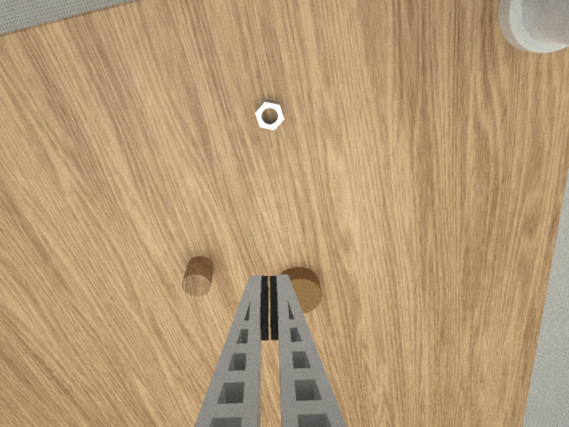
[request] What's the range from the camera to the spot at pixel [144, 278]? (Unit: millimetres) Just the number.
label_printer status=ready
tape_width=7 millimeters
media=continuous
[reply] 478
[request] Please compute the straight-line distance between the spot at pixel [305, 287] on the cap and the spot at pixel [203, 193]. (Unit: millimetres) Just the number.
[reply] 174
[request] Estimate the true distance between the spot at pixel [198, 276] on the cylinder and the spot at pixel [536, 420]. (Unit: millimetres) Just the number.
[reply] 2540
